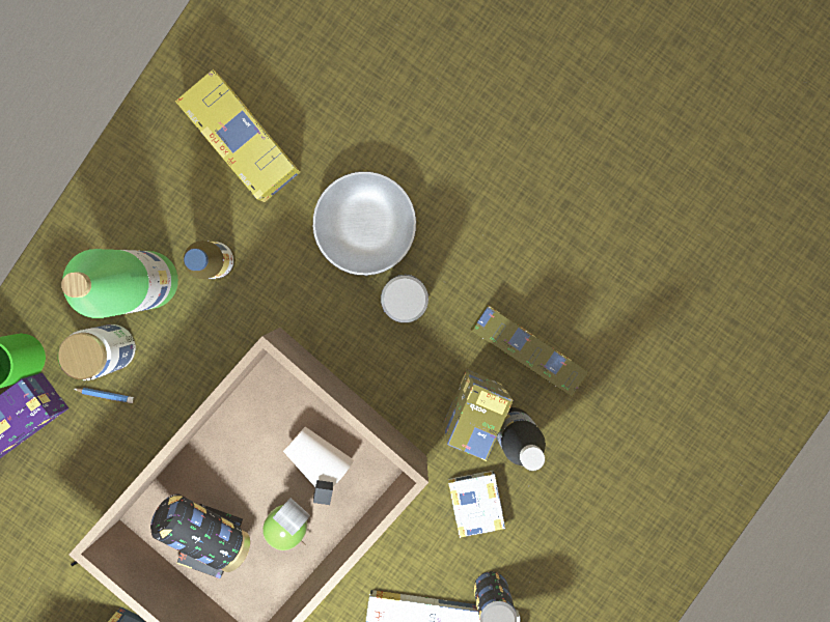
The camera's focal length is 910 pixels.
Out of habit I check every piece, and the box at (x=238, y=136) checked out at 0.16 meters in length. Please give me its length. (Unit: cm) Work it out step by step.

True span = 16.0 cm (your figure)
Answer: 16.0 cm
